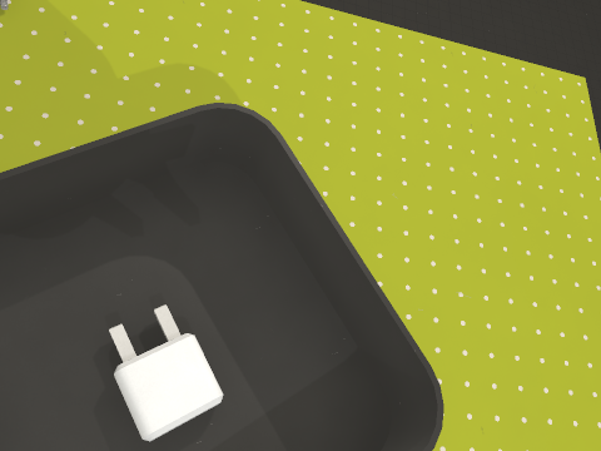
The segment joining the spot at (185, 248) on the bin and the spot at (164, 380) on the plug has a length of 7.3 centimetres.
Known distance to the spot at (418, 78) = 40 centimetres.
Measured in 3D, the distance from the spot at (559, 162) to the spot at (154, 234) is 29.3 centimetres.
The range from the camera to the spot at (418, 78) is 40 centimetres.
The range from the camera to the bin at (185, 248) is 30.2 centimetres.
